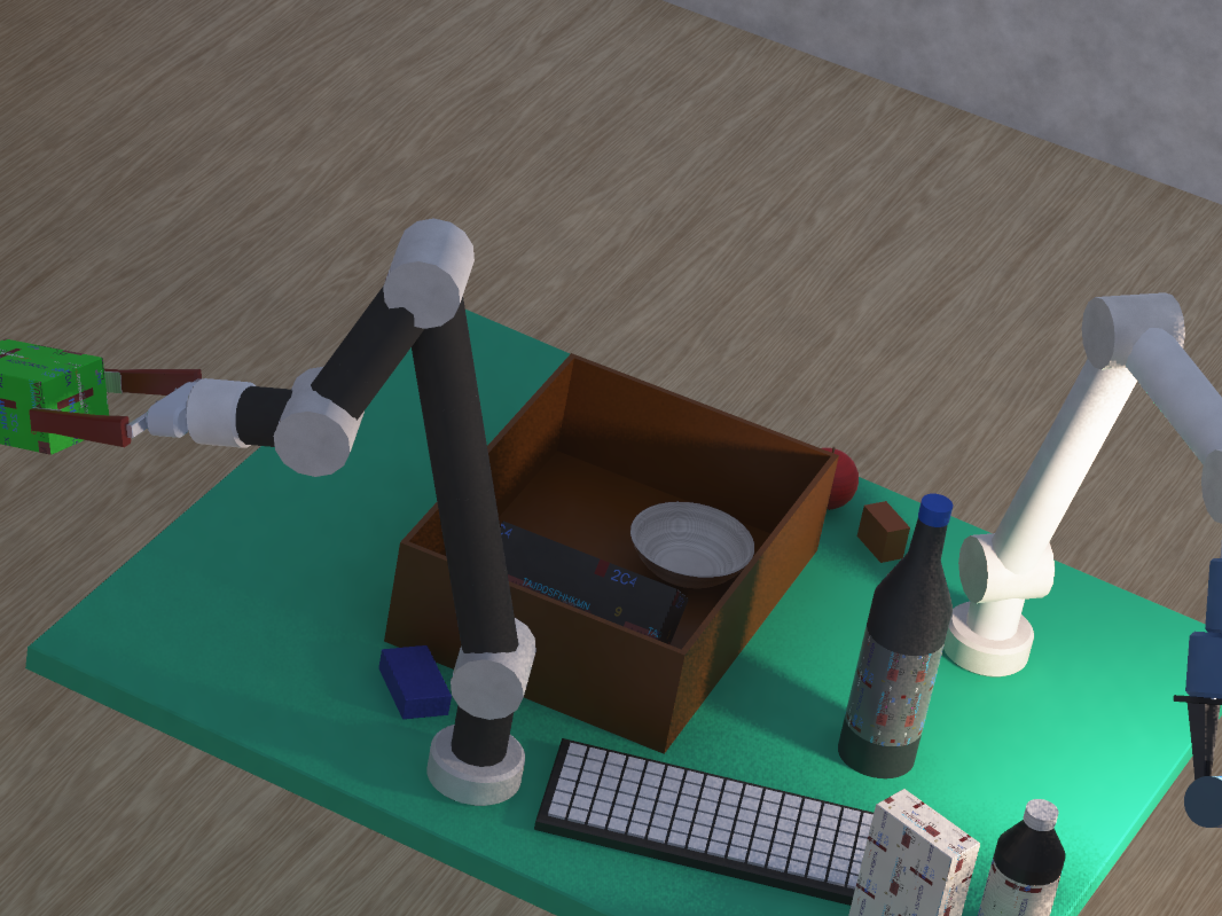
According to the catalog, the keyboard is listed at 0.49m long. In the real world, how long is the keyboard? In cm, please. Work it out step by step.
True span = 49.0 cm (as stated)
So the length is 49.0 cm.
